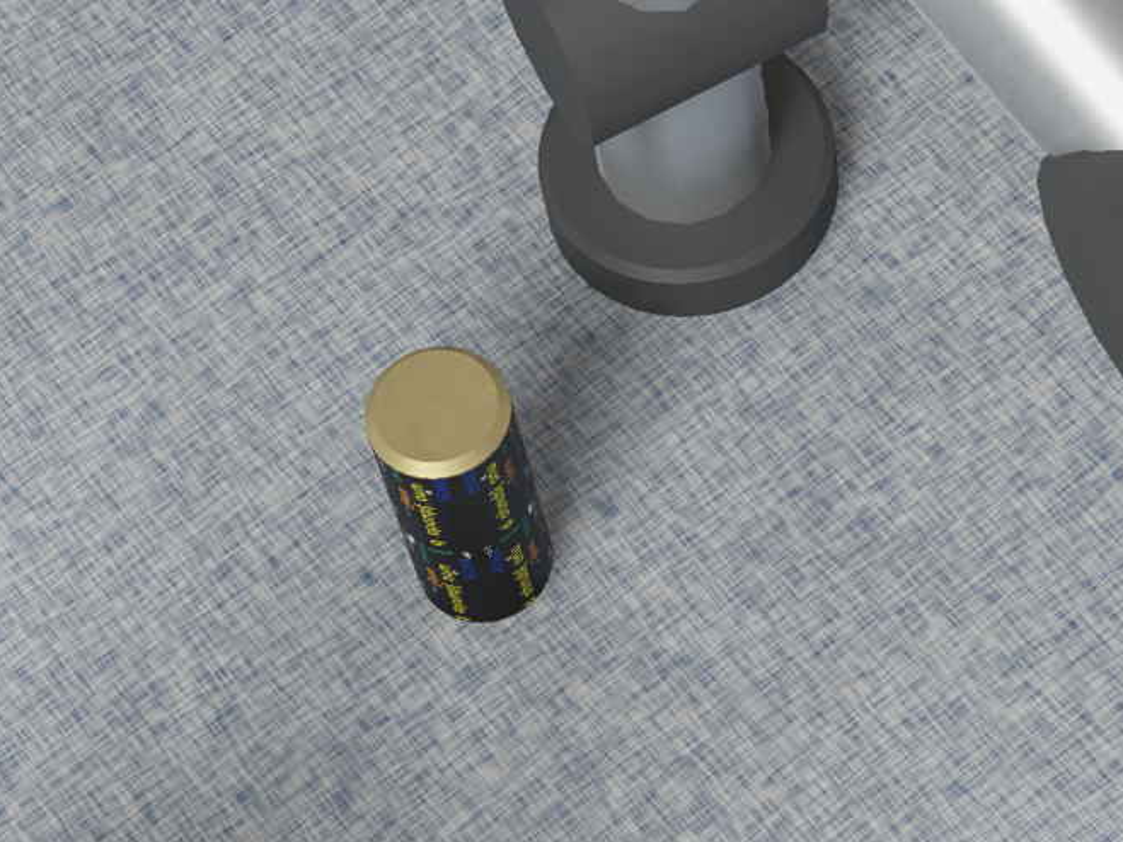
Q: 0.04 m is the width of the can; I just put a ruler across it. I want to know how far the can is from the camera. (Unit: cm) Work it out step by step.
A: True span ~ 4.0 cm (as stated)
Edge pixels: (392, 507), (528, 462)
Apparent span = sqrt((528 - 392)**2 + (507 - 462)**2) = 143 px
Focal length ~ 4080 px
Distance = focal length * true span / apparent span = 4080 * 4.0 / 143 = 114.1 cm
